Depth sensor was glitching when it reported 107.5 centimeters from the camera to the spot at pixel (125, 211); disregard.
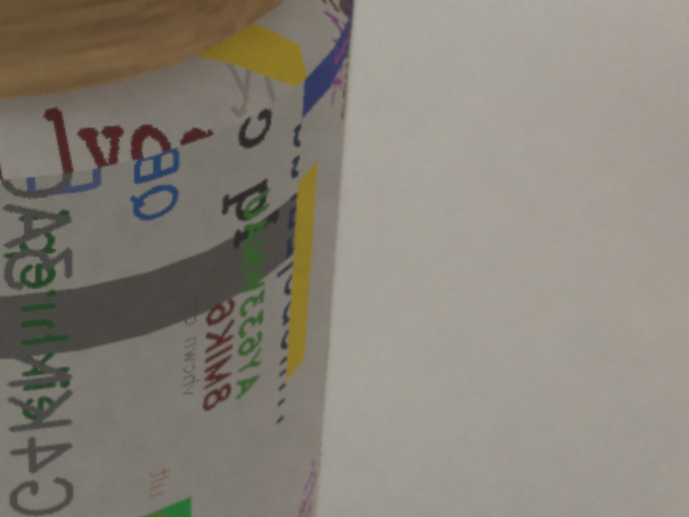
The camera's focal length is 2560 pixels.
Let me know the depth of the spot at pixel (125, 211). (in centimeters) about 22.6 cm
